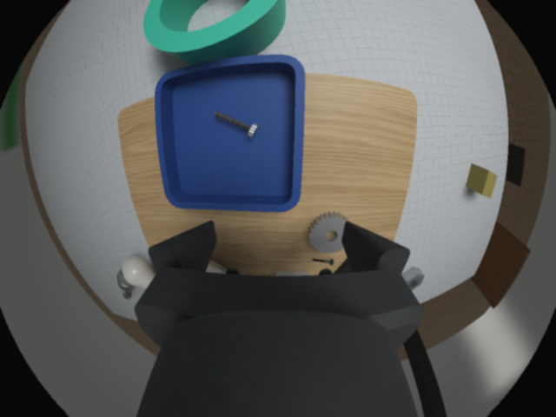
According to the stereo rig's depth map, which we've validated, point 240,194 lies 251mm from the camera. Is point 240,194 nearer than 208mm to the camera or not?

nope

